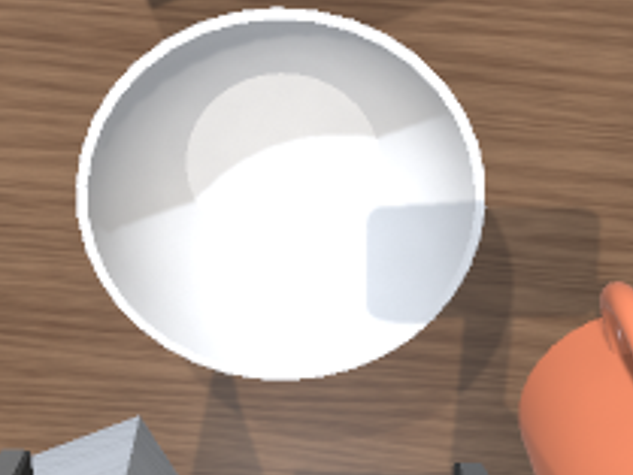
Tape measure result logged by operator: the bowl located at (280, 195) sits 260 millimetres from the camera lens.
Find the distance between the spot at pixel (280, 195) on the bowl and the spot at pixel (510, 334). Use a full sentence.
Between the spot at pixel (280, 195) on the bowl and the spot at pixel (510, 334), the distance is 85 millimetres.

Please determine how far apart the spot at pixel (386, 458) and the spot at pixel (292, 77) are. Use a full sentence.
Measured point to point, the spot at pixel (386, 458) and the spot at pixel (292, 77) are 133 millimetres apart.

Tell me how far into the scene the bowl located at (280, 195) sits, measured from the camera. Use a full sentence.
Relative to the camera, the bowl located at (280, 195) sits at a depth of 260 millimetres.

